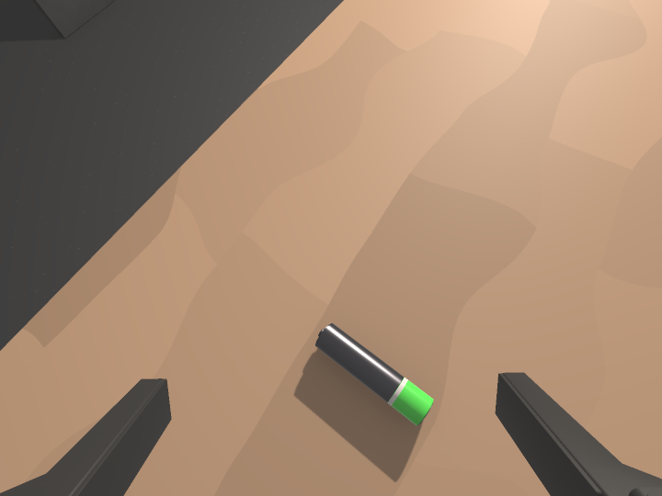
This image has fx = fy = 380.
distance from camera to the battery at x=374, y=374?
5.1 inches
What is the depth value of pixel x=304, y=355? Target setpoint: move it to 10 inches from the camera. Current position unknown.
5.7 inches
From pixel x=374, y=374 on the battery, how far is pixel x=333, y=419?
0.9 inches
